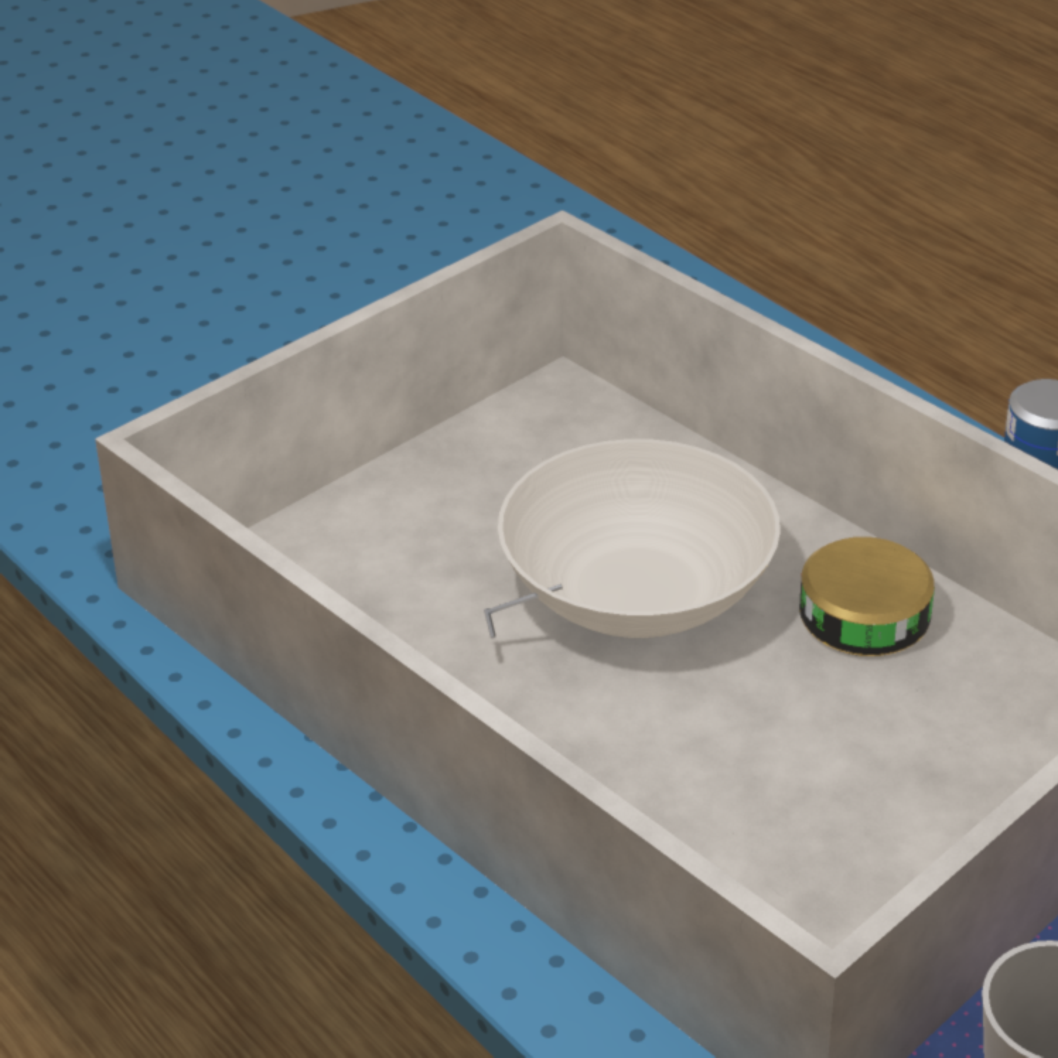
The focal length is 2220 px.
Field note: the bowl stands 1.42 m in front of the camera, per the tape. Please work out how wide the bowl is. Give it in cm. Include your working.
Distance = 142.0 cm, as given
Opposite edges: (500, 538), (778, 538)
Size in pixels = 778 - 500 = 278 px
Actual size = distance · size in pixels / focal length = 142.0 · 278 / 2220 = 17.8 cm
